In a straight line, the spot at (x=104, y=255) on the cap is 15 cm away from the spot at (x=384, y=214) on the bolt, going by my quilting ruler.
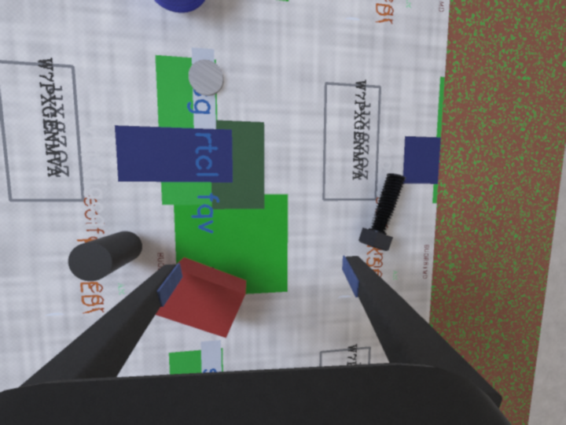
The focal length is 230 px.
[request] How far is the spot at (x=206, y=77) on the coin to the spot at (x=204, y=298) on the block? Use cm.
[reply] 12.3
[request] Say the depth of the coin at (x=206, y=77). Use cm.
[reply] 13.2
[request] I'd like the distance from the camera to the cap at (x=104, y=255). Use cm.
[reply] 10.7
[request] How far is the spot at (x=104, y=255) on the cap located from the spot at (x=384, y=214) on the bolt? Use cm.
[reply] 15
